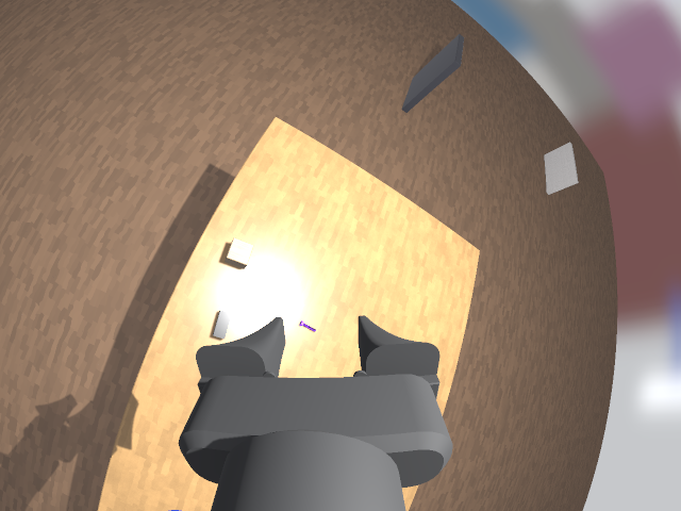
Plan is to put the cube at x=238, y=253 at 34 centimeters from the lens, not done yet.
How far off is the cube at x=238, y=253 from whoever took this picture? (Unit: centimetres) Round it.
55
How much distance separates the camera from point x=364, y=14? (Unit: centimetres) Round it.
204
